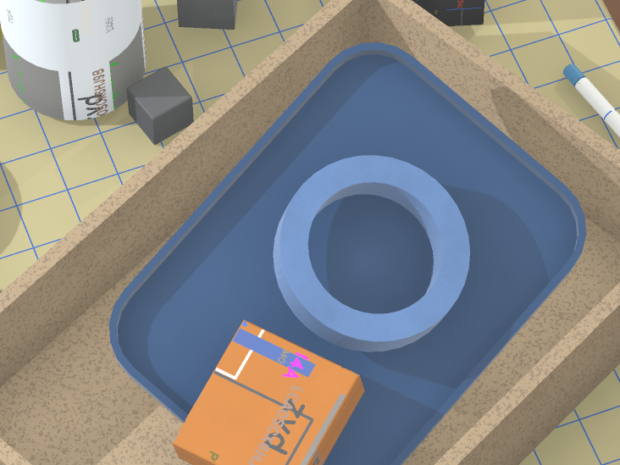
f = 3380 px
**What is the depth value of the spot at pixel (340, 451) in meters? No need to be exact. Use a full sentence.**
The depth at the spot at pixel (340, 451) is 1.9m.

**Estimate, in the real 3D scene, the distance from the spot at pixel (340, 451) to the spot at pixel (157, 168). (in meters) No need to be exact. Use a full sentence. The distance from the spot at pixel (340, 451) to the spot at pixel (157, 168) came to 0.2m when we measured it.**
Going straight from the spot at pixel (340, 451) to the spot at pixel (157, 168) covers 0.2m.

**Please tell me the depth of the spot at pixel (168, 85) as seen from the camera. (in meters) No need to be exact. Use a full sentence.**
The spot at pixel (168, 85) has a depth from the camera of 2.1m.

